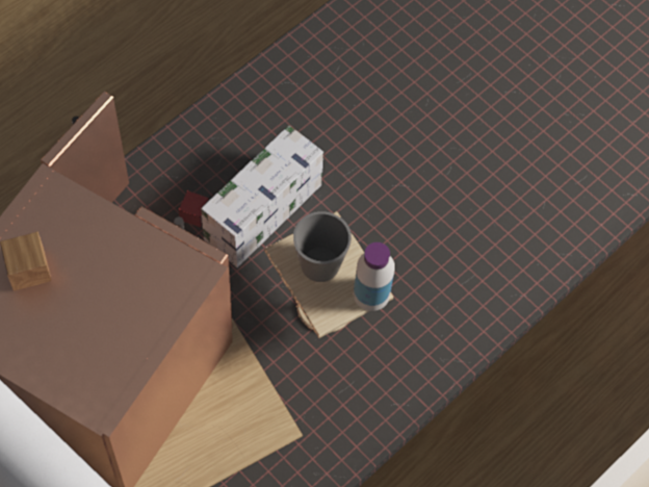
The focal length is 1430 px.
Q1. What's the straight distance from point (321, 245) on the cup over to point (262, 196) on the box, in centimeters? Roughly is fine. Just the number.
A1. 12

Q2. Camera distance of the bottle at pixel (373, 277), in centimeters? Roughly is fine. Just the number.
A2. 170

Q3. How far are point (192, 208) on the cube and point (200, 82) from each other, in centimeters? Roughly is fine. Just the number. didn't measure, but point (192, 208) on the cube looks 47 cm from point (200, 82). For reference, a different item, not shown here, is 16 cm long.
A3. 102

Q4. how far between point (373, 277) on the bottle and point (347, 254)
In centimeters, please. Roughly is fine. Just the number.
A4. 12

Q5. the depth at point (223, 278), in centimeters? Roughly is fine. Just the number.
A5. 167

